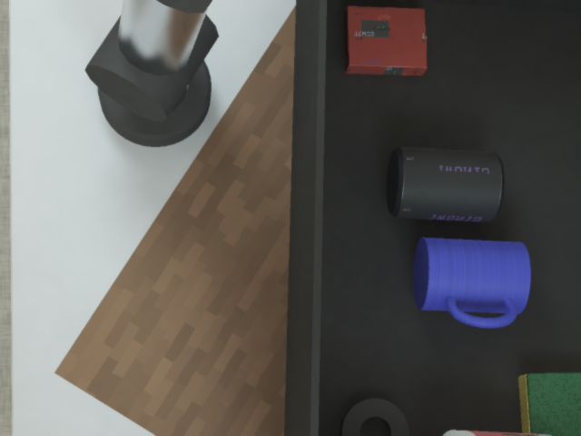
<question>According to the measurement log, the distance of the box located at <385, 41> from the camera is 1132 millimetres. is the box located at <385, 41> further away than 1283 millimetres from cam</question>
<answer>no</answer>
